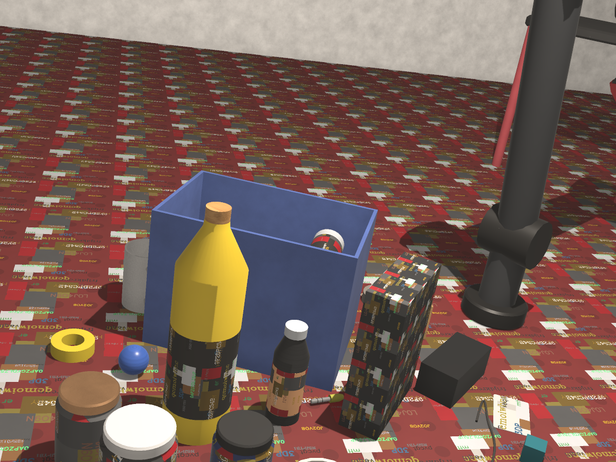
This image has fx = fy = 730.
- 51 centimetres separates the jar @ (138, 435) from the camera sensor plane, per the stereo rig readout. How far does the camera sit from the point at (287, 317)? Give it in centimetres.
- In camera coordinates, the point at (287, 317) has a depth of 75.2 centimeters.
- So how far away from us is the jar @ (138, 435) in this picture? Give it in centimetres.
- The depth at the jar @ (138, 435) is 51 centimeters.
